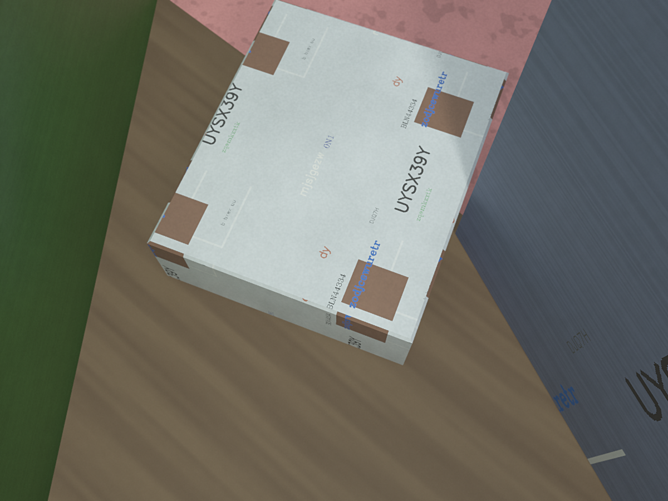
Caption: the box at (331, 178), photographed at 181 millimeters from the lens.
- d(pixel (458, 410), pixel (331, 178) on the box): 68 millimeters
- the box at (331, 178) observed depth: 181 millimeters
